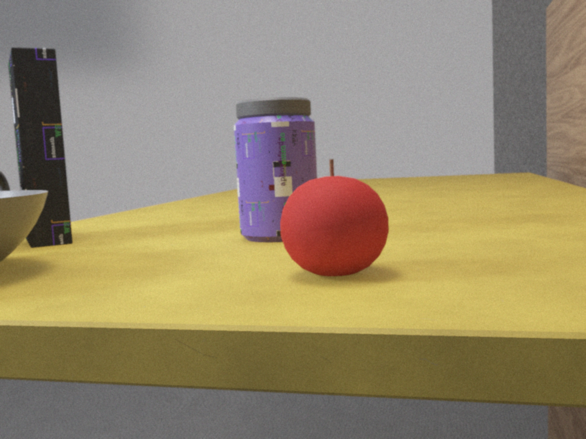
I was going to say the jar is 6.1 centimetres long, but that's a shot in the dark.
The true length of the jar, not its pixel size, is 11.9 centimetres.
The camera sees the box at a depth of 54.6 centimetres.
